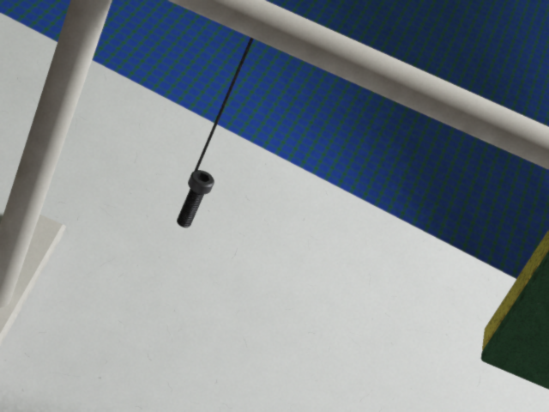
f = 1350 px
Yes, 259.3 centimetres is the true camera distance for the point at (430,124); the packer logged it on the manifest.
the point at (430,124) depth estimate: 259.3 centimetres
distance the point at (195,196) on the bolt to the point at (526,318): 17.4 centimetres
